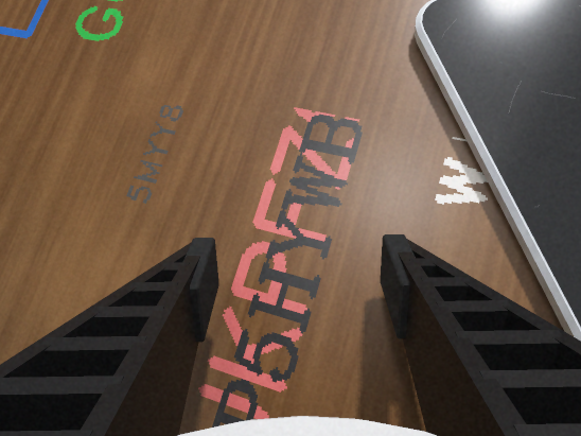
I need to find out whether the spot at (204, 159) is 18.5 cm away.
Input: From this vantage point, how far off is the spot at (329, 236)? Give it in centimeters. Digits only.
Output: 14.8
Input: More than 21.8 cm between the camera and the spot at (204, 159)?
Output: no
